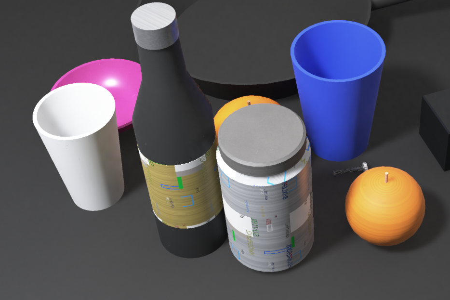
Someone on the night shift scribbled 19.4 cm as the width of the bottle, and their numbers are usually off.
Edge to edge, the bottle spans 5.8 cm.
